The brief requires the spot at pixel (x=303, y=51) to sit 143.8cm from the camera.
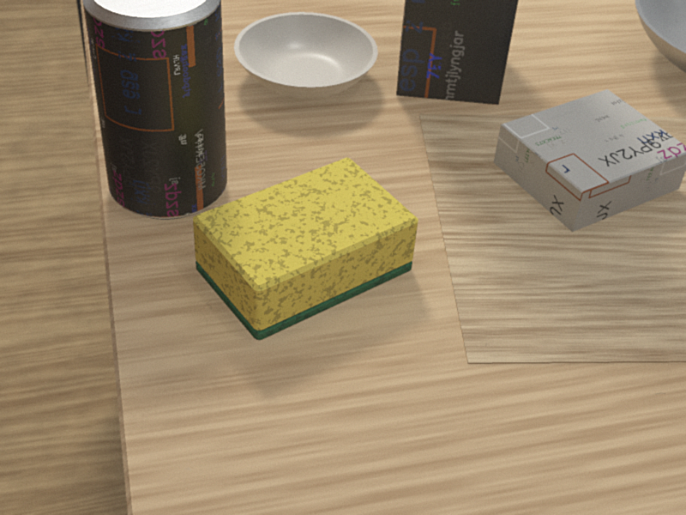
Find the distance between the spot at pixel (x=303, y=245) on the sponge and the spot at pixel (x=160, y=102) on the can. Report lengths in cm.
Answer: 9.9cm
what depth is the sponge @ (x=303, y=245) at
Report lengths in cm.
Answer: 47cm
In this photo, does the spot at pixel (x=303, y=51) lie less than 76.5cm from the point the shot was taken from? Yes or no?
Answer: yes
